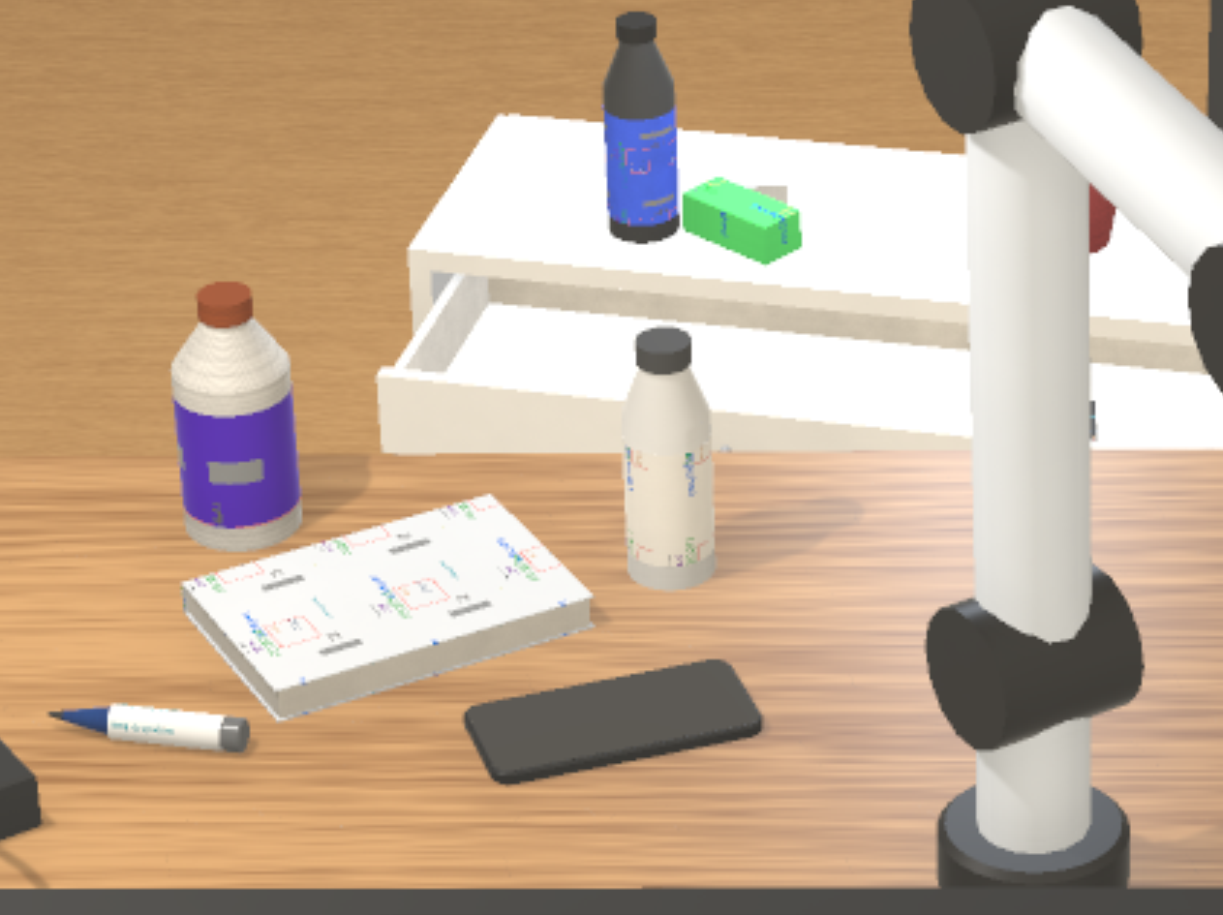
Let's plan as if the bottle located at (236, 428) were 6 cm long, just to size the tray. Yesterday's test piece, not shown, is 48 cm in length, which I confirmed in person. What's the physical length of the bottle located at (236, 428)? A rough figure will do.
15 cm

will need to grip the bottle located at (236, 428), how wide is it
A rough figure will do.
6 cm

